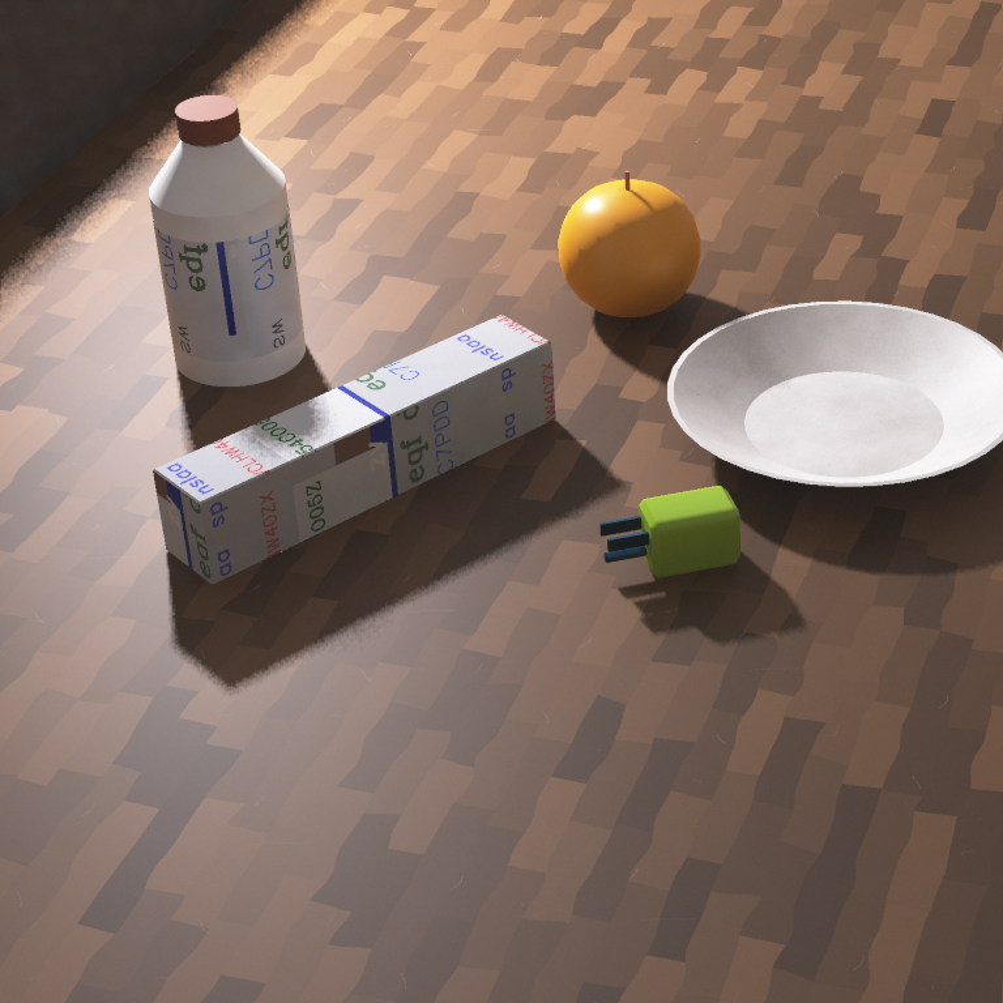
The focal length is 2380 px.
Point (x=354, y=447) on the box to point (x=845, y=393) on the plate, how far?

25 cm

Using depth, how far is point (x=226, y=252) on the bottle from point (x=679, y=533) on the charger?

28.4 cm

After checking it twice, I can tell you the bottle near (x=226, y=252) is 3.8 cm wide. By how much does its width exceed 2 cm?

1.8 cm

